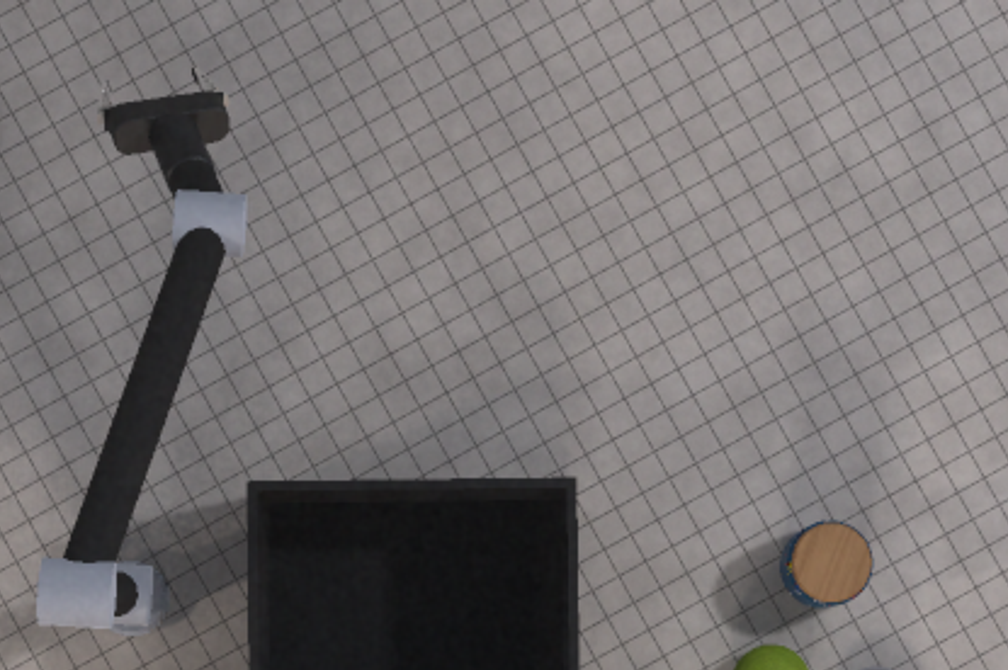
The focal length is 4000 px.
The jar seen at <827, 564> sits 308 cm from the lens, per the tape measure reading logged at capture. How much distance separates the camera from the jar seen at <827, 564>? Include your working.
Depth = 308.0 cm (from the question)
So the depth is 308.0 cm.
